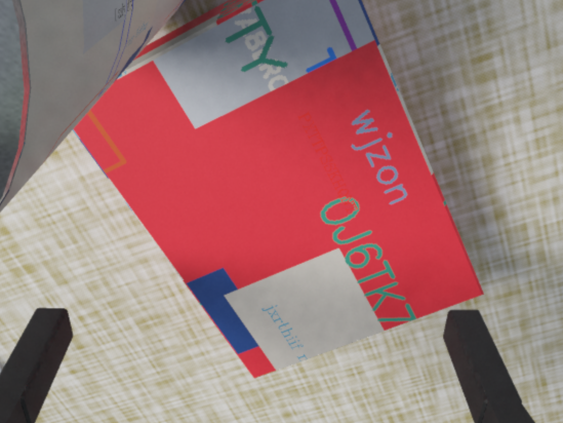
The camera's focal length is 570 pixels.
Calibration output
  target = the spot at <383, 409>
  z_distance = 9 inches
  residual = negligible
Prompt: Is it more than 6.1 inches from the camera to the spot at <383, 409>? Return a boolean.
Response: True

